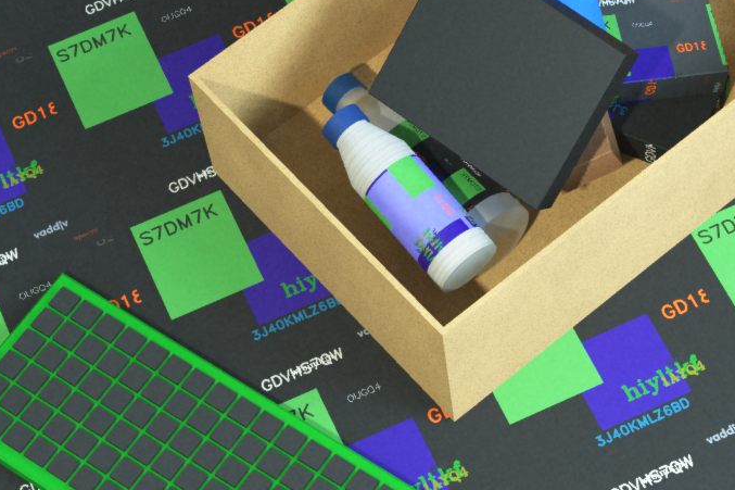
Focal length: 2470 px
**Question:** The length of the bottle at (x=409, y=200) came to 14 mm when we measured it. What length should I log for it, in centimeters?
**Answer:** That 14 mm doesn't fit this picture. I'd estimate 14cm.

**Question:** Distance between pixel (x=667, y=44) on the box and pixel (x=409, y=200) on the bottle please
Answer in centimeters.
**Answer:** ~22cm

